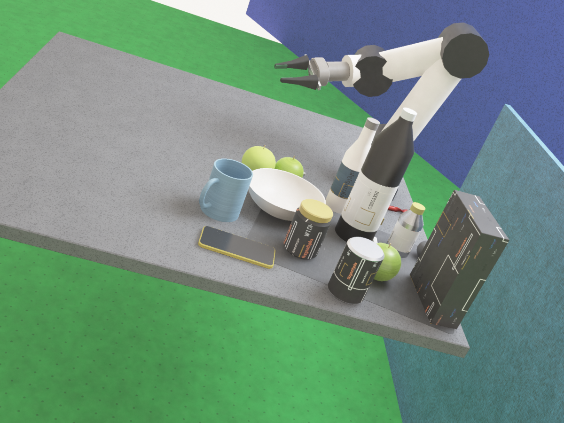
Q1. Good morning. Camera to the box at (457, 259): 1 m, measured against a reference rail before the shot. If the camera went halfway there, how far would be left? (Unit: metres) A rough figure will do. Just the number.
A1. 0.5

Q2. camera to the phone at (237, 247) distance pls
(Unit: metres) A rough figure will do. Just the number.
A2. 1

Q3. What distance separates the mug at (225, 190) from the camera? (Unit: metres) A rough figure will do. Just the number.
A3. 1.1

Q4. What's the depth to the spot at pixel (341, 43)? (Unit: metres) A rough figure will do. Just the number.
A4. 4

